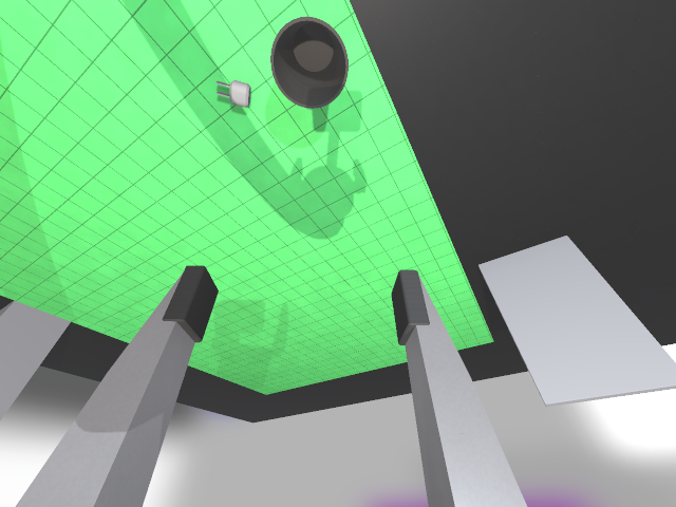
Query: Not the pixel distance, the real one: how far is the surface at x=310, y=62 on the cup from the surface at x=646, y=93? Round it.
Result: 1.71 m
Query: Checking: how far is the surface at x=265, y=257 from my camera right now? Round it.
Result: 0.62 m
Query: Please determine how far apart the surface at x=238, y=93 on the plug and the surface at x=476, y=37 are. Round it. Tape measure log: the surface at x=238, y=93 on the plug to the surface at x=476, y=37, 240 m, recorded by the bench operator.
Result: About 1.15 m, going by the photo. Is 240 m a typo?
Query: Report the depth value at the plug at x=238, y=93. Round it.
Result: 0.36 m
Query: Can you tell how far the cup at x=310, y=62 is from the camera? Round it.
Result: 0.35 m
